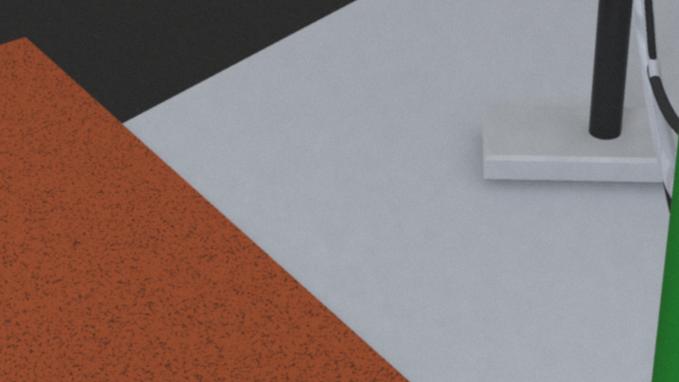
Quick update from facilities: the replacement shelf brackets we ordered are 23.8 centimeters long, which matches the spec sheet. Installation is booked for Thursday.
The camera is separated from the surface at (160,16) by 233.8 centimeters.
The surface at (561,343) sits 76.6 centimeters from the camera.
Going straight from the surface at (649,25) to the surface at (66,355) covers 28.9 centimeters.
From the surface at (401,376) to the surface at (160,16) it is 164.7 centimeters.
